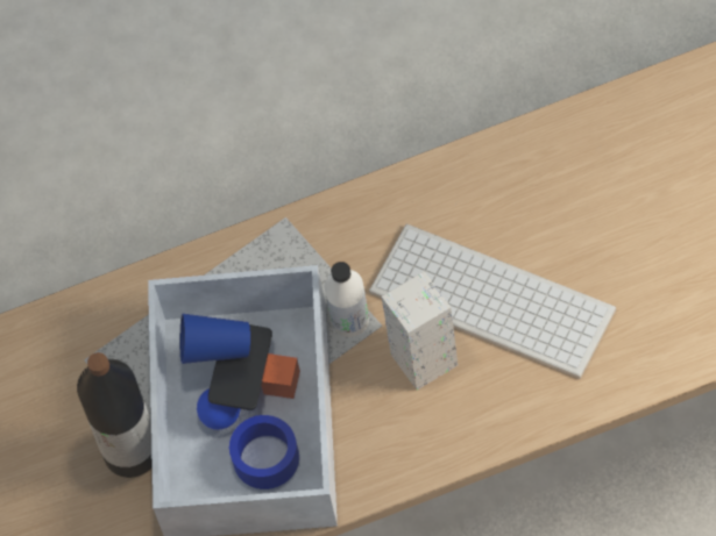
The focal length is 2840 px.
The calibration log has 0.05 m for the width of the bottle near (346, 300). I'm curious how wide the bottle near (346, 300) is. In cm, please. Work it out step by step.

Real size = 5.0 cm, as given
There's nothing to calculate: the width is 5.0 cm.
